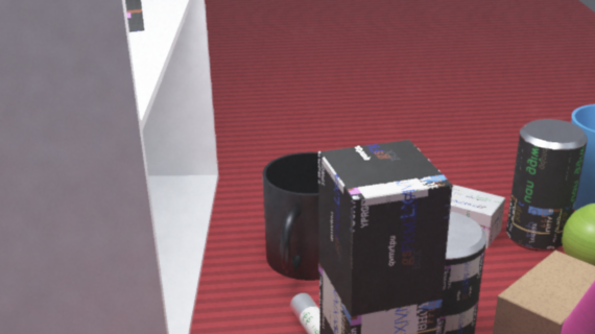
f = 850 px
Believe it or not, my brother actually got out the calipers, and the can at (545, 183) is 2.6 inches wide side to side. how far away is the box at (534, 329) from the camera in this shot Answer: 25.6 inches
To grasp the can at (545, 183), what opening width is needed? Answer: 2.6 inches
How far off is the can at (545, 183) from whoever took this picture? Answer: 33.4 inches
